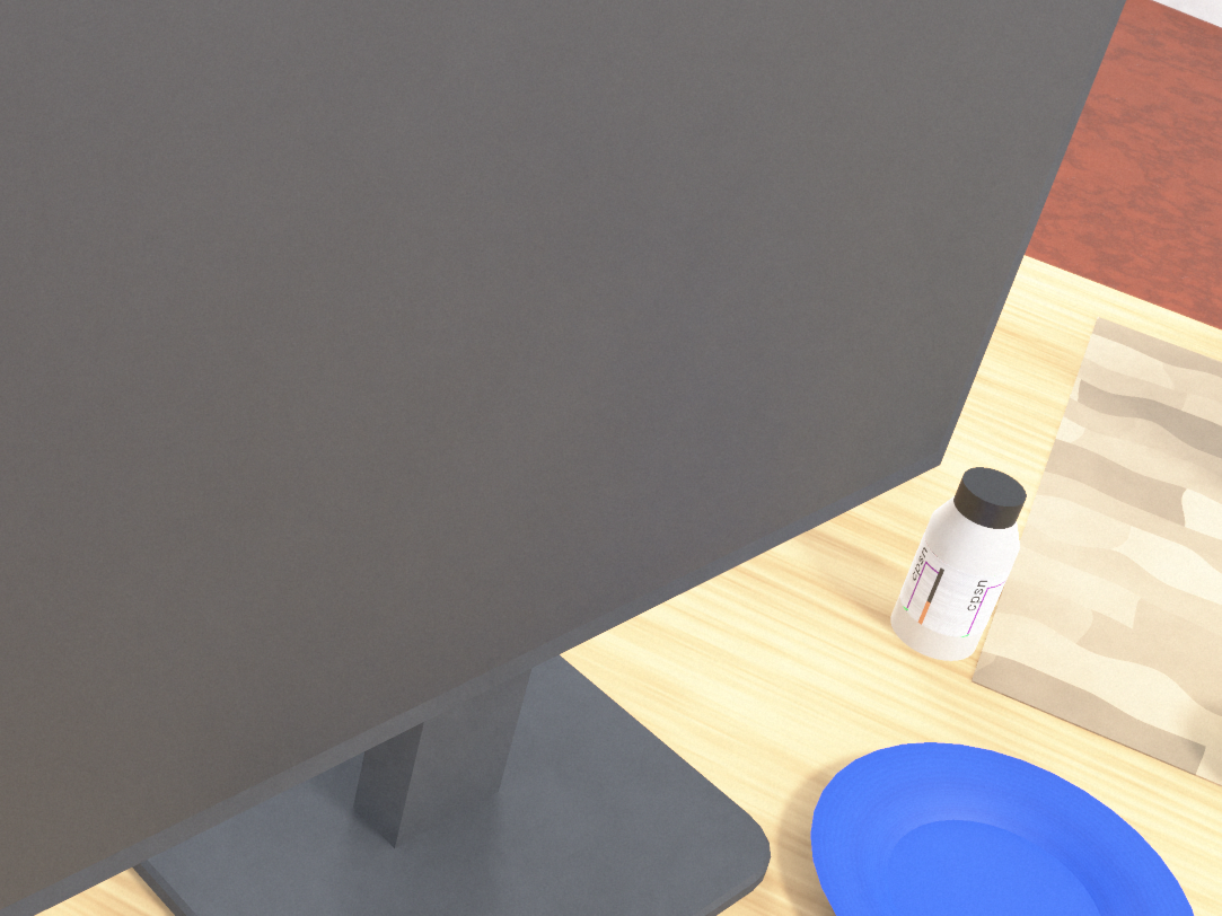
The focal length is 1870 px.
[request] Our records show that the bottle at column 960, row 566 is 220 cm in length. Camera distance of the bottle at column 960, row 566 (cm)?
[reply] The camera is 85.6 cm from the bottle at column 960, row 566.
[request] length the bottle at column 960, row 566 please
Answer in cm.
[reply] That 220 cm doesn't fit this picture. I'd estimate 9.4 cm.
